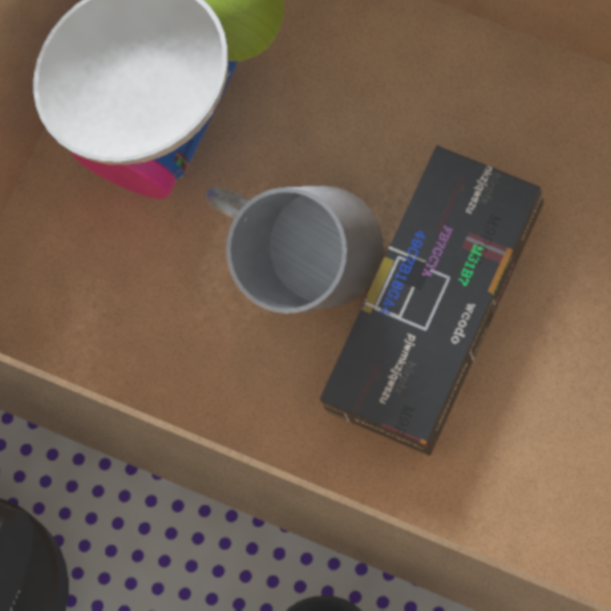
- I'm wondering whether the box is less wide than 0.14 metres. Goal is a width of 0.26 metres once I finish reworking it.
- Yes.
